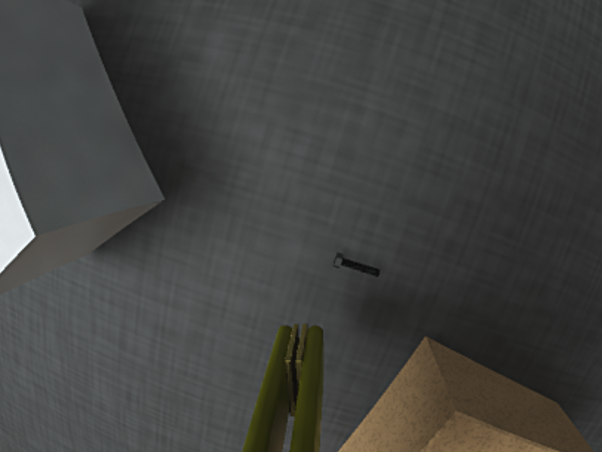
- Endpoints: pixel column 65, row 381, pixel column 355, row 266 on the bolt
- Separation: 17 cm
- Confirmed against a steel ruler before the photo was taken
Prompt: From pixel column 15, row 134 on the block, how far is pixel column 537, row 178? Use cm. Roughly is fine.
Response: Around 17 cm.

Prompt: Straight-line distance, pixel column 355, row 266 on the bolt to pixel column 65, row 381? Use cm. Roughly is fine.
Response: 17 cm.

